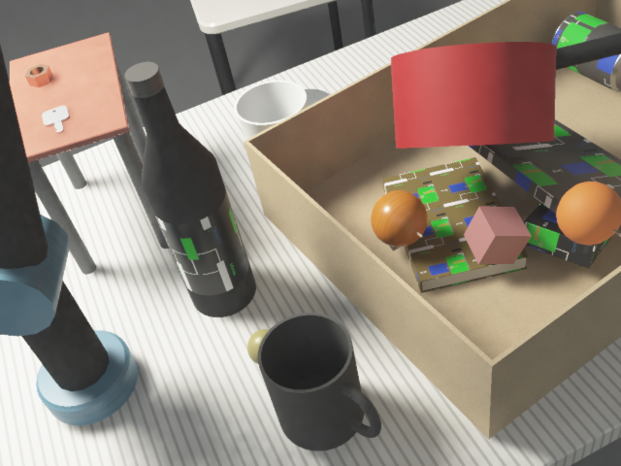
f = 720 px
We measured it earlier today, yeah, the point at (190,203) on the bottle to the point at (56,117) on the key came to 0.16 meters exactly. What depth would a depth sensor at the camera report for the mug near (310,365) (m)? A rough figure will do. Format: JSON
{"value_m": 0.55}
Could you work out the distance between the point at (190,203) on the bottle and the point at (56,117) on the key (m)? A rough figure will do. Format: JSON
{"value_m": 0.16}
